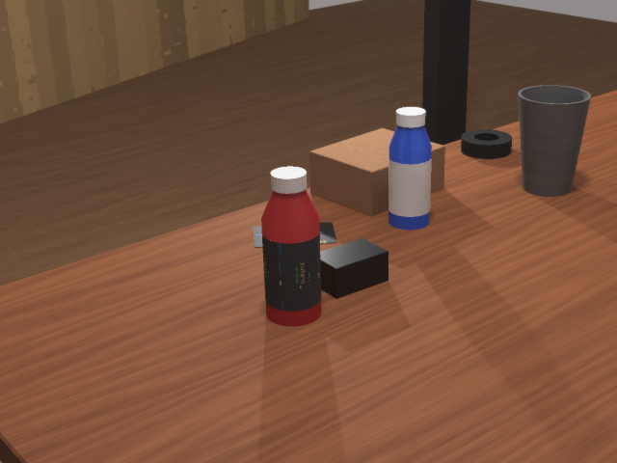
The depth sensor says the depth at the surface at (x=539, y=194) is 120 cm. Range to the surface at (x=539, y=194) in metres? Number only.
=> 1.2
